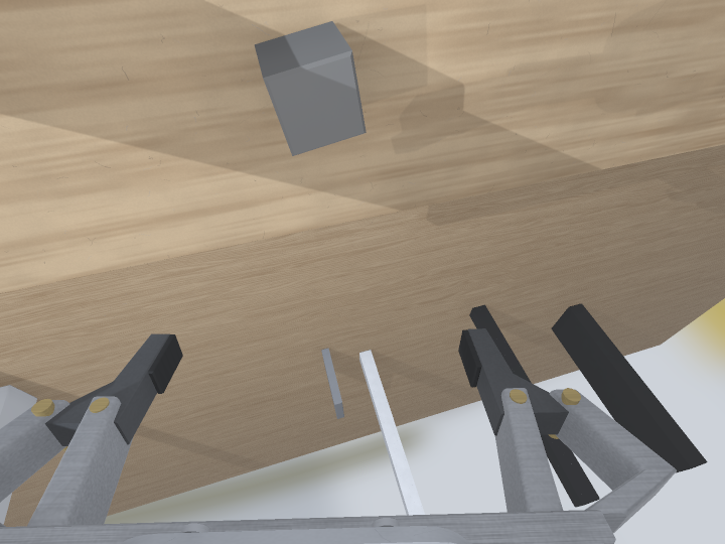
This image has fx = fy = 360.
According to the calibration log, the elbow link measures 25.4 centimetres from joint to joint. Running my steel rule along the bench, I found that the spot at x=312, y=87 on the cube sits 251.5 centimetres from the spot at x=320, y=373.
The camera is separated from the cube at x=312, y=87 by 13.8 centimetres.
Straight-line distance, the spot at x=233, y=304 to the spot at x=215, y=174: 158.8 centimetres.
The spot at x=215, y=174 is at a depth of 19.2 centimetres.
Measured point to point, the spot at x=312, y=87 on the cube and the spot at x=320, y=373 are 251.5 centimetres apart.
